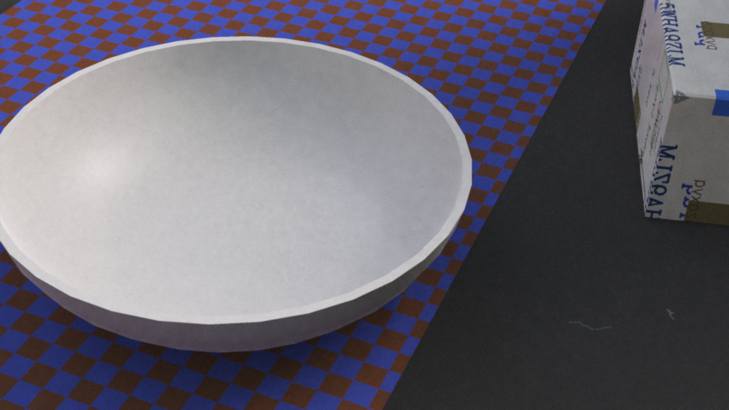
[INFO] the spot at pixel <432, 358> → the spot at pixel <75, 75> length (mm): 163
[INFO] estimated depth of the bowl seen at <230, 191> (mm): 403
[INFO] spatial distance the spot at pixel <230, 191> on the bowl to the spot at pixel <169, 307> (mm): 64
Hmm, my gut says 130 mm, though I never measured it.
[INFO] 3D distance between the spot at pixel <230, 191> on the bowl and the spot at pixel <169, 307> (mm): 64
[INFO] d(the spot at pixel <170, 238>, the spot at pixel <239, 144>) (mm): 53
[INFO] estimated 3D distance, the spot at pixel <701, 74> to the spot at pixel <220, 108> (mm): 176
